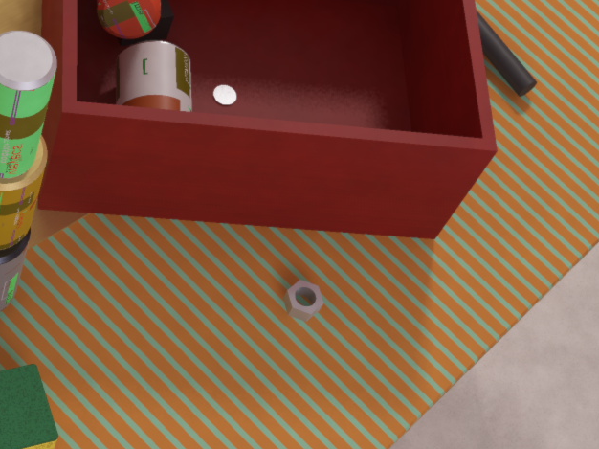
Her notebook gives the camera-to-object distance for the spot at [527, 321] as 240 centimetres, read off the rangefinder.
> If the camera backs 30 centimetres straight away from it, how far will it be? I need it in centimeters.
270 centimetres
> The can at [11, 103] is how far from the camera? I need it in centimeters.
roughly 113.2 centimetres
